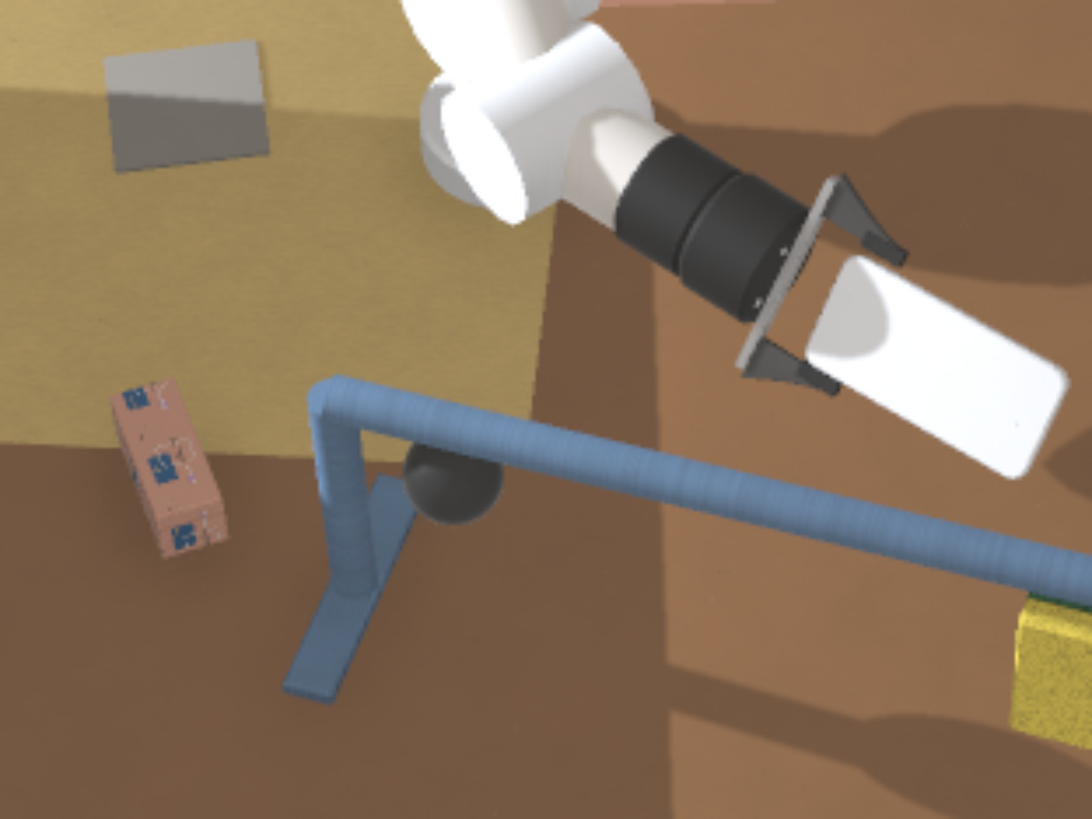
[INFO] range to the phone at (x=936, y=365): 8.1 ft
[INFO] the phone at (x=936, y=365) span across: 0.2 ft
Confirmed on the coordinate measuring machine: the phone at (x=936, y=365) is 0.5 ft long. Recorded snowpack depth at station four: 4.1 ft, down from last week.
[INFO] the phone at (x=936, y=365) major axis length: 0.5 ft
